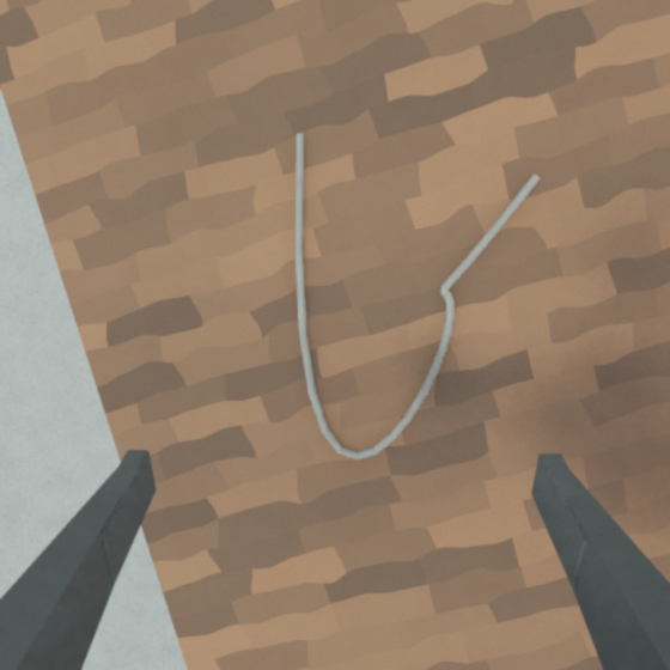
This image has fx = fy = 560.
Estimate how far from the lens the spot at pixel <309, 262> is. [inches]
15.7
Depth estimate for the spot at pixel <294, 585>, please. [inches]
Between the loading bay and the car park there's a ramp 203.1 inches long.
16.6
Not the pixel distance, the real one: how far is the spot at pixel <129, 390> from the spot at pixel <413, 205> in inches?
9.7
